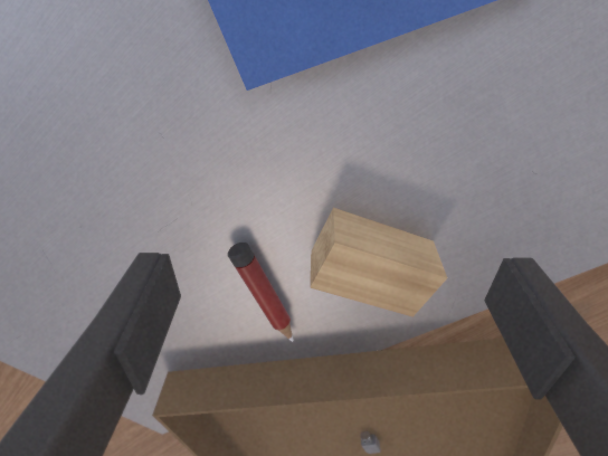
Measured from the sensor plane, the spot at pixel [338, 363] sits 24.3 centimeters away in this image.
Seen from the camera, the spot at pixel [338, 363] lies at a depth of 24.3 centimeters.
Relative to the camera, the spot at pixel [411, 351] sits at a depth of 23.8 centimeters.
